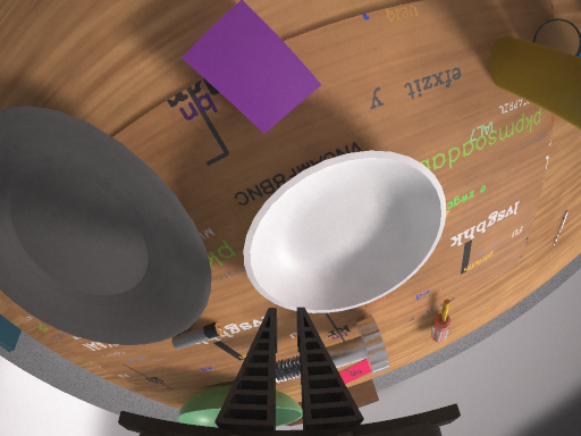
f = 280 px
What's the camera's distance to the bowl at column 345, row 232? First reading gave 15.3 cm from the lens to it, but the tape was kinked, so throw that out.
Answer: 14.7 cm
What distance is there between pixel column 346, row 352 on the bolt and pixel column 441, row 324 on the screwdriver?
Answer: 11.4 cm
